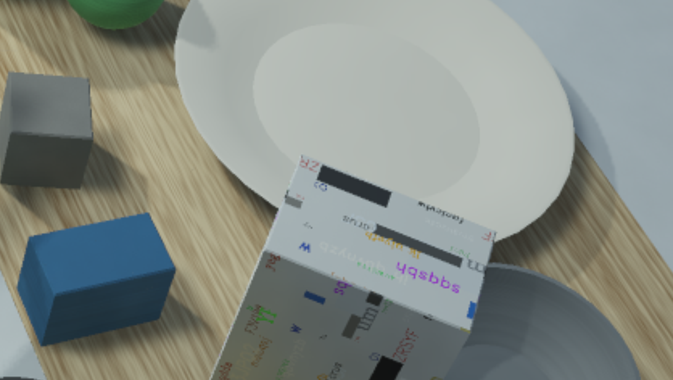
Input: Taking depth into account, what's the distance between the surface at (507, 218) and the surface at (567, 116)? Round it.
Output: 0.1 m
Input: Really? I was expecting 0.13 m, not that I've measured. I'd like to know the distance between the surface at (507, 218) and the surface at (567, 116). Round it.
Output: 0.1 m
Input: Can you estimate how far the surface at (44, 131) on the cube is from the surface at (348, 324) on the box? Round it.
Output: 0.25 m
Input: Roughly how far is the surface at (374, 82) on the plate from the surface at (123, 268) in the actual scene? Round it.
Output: 0.26 m
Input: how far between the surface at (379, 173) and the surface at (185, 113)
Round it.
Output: 0.12 m
